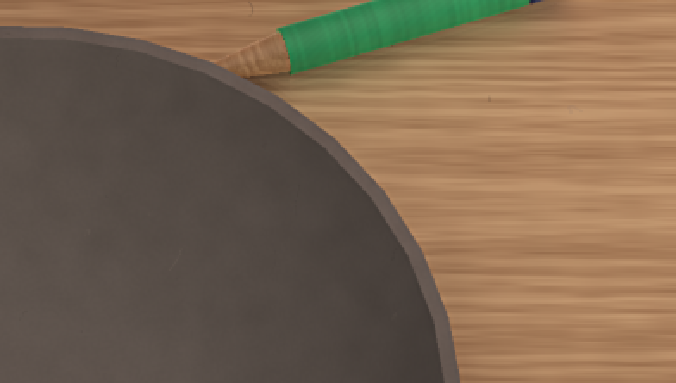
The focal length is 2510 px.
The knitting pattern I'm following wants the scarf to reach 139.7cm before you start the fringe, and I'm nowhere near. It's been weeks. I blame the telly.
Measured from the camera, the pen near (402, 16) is 55.3cm away.
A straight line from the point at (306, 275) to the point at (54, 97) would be 6.5cm long.
